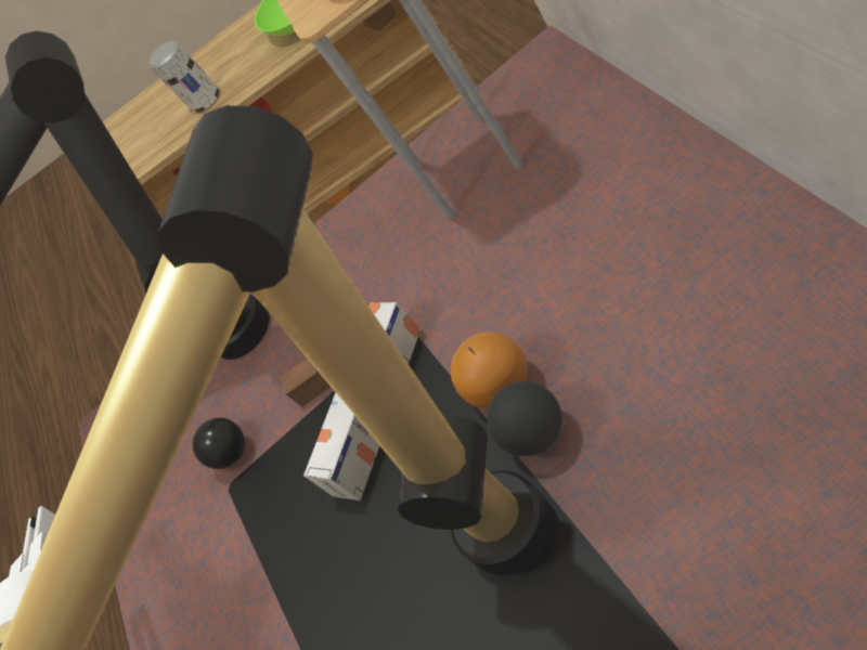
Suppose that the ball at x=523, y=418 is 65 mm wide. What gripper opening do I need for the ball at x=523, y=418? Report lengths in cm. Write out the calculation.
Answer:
Real size = 6.5 cm, as given
No estimate is needed, so the answer is 6.5 cm.
